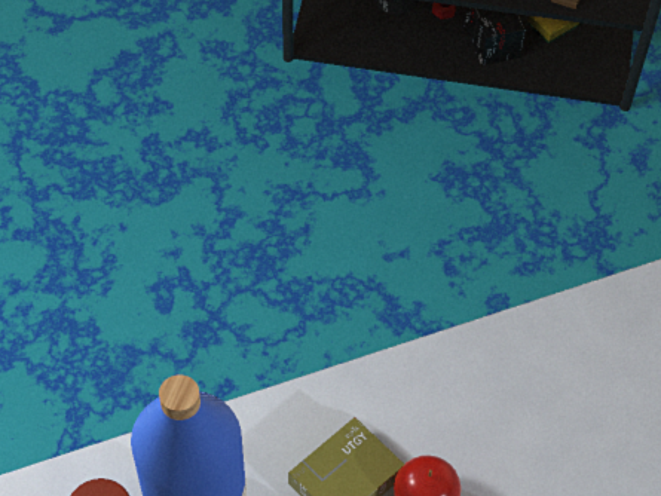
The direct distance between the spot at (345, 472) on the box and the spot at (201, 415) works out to 291 mm.
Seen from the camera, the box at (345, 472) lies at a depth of 1364 mm.
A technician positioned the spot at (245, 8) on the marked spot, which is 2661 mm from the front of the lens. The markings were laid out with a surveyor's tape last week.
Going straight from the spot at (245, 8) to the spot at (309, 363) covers 733 mm.
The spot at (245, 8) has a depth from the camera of 2661 mm.
